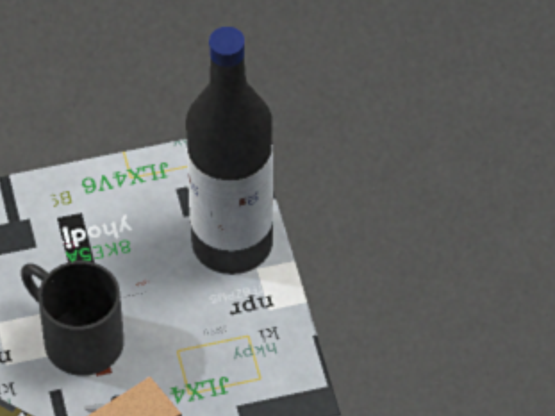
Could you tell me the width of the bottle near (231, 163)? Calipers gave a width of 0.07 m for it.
0.07 m

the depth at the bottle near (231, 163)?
approximately 2.44 m

